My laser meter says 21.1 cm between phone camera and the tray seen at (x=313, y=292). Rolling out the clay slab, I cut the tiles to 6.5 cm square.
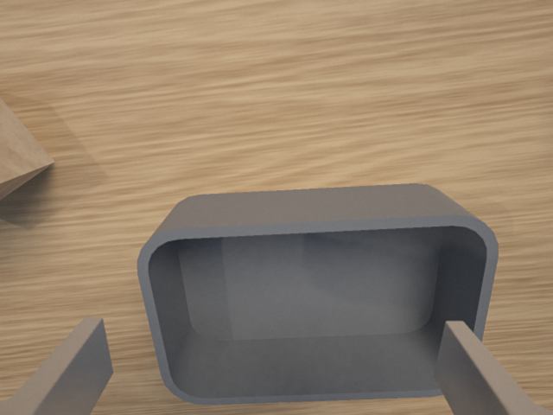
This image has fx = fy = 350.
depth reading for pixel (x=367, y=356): 20.5 cm.
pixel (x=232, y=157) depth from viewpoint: 18.5 cm.
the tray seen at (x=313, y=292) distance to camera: 21.1 cm.
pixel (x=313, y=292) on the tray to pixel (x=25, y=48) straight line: 19.7 cm.
